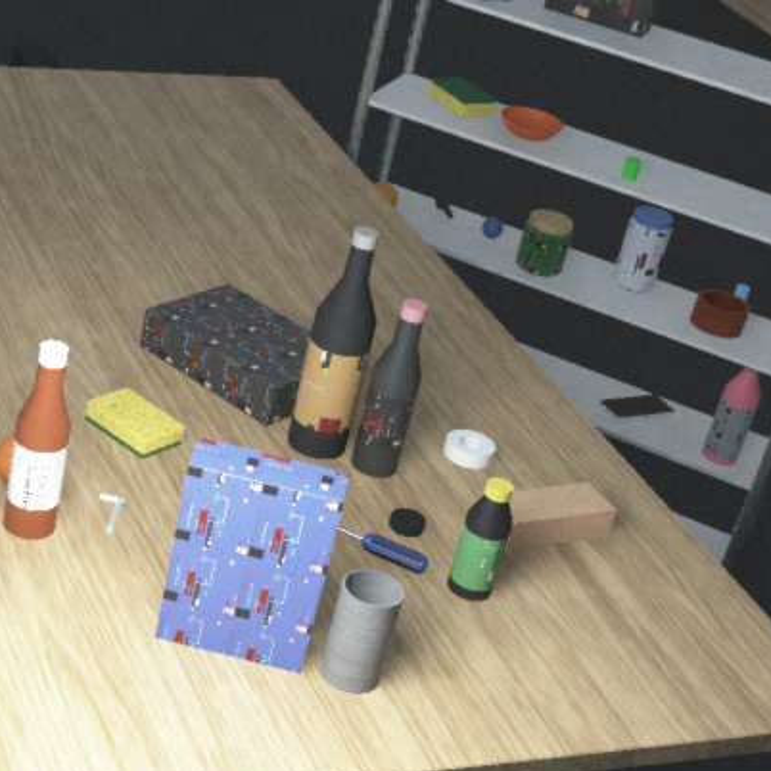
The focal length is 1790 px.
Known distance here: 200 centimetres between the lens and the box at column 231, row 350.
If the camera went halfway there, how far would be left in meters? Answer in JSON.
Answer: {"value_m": 1}
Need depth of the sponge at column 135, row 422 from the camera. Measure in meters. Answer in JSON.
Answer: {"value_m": 1.88}
